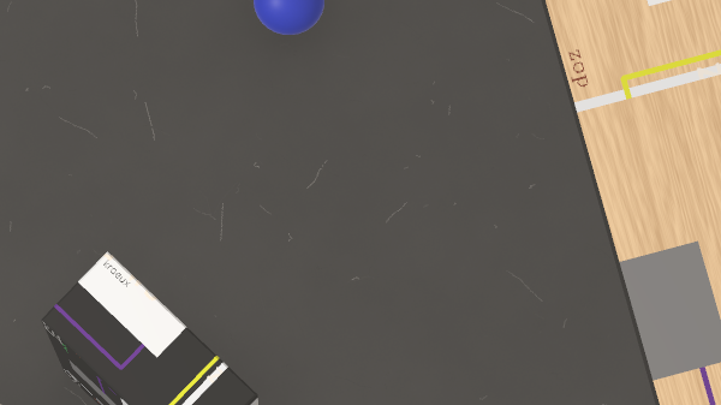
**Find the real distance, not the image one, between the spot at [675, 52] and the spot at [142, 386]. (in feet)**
3.8 ft

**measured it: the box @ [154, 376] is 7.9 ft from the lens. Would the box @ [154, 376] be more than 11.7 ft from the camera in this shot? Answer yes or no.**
no

